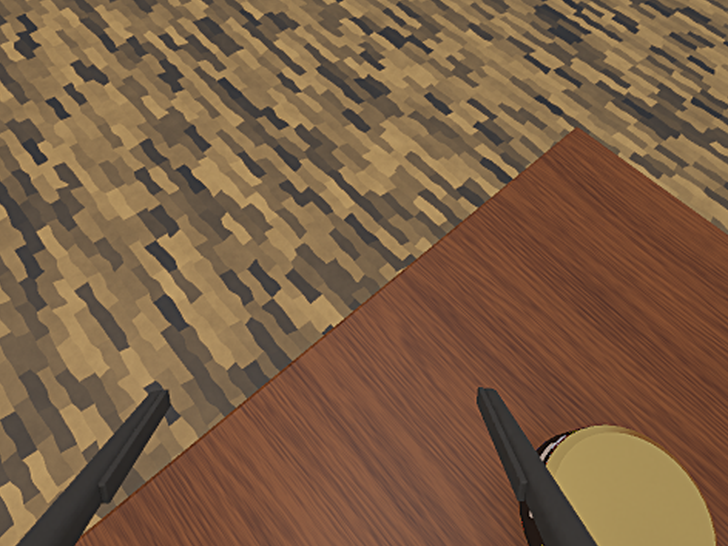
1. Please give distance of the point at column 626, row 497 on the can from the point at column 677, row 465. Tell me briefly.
That's roughly 0.034 meters.
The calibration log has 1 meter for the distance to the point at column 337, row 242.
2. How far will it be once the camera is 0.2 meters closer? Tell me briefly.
It works out to 0.8 meters.
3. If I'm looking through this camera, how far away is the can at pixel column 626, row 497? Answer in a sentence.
The camera is 0.21 meters from the can at pixel column 626, row 497.
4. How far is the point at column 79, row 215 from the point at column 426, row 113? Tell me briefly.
It comes to 0.882 meters.
